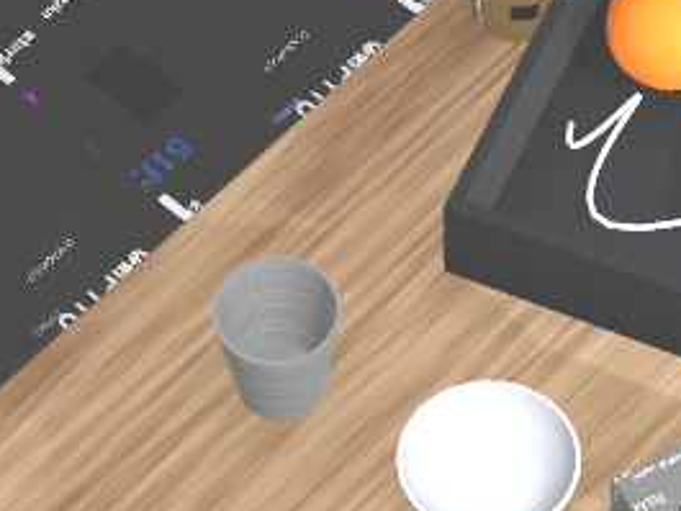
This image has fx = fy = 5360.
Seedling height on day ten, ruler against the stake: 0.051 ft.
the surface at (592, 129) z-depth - 11.5 ft
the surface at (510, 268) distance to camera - 11.2 ft
